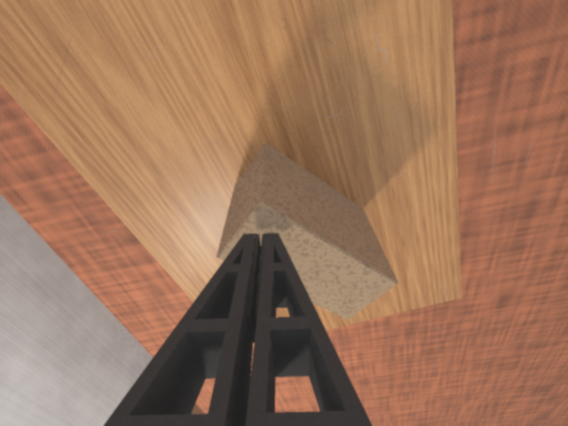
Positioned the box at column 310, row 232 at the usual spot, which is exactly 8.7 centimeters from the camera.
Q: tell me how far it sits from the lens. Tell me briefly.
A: 8.7 centimeters from the camera.
